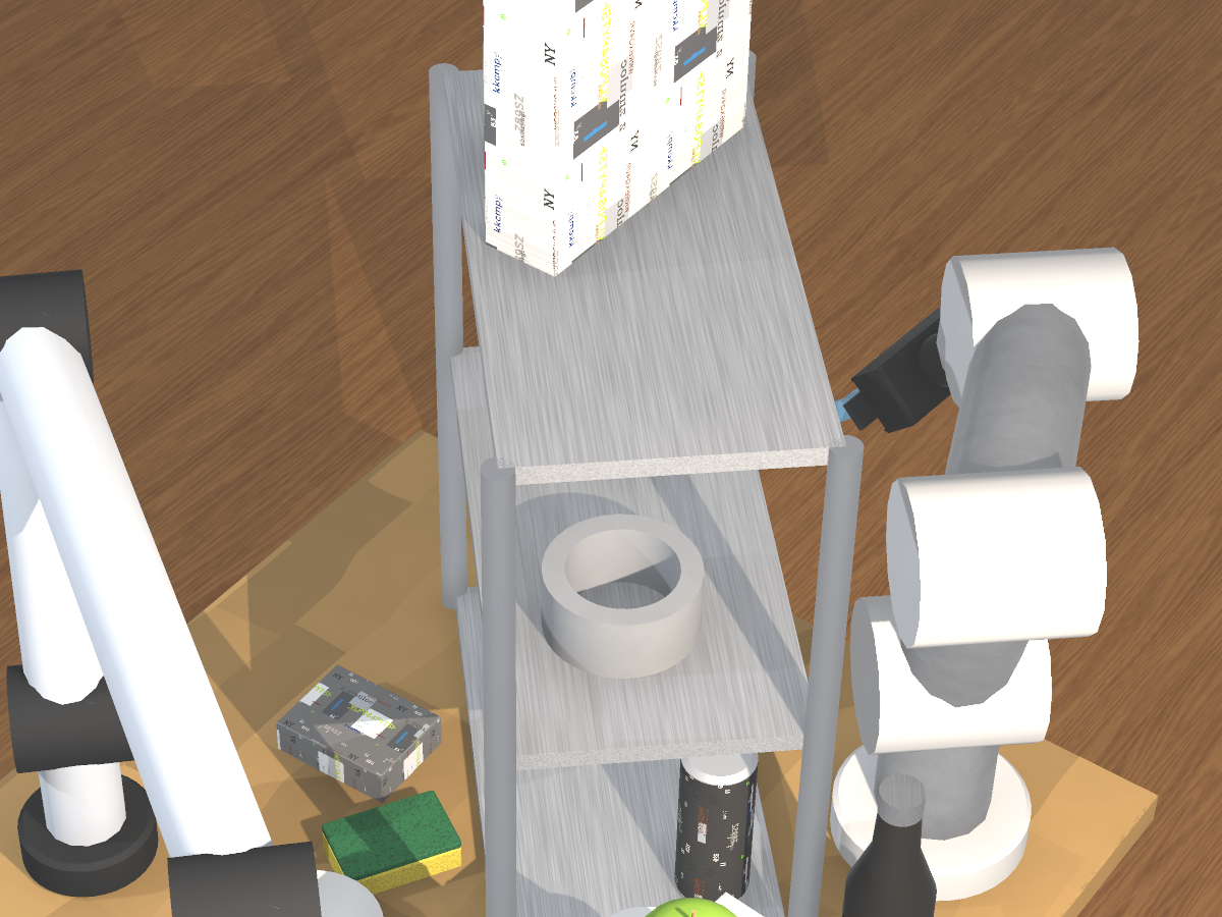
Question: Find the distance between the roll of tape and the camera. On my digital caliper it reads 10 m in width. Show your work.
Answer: 10 m can't be right, so I'll go by the picture.
Real size: about 10.3 cm
Endpoints: (542, 596), (702, 596)
Apparent size = 702 - 542 = 160 px
Focal length: about 3020 px
Distance = focal length * real size / apparent size = 3020 * 10.3 / 160 = 194.4 cm
